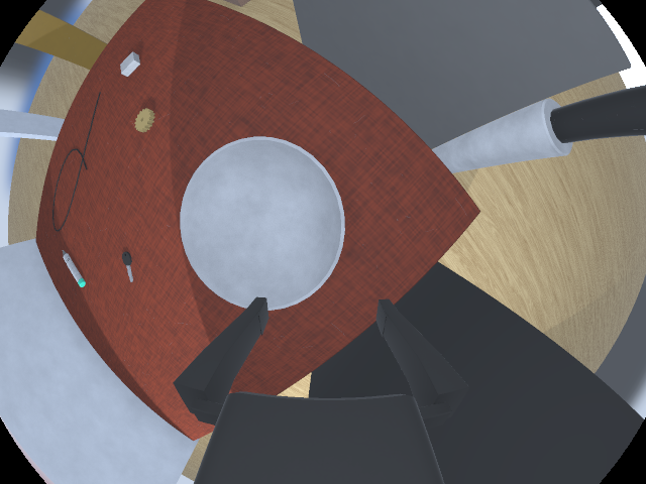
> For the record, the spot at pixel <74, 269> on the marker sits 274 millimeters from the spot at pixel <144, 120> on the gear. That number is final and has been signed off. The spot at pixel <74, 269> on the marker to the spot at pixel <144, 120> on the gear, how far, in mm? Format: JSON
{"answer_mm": 274}
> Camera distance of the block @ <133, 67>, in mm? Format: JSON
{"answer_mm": 154}
